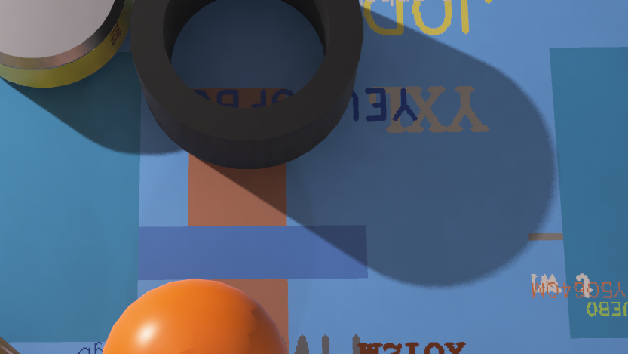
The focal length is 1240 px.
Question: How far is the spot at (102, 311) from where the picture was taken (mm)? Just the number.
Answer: 573

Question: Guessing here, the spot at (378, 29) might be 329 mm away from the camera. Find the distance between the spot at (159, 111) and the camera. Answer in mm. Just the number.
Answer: 563

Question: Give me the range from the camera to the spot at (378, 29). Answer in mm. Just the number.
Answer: 614

